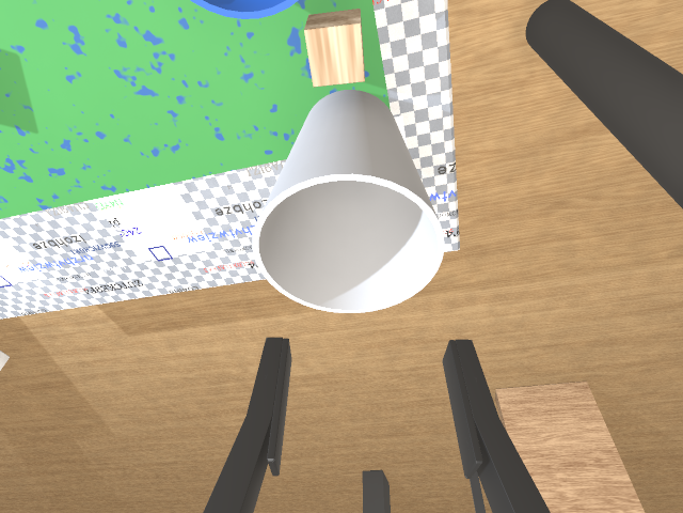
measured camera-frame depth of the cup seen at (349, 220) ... 26cm
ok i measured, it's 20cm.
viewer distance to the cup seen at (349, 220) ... 20cm
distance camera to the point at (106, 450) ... 185cm
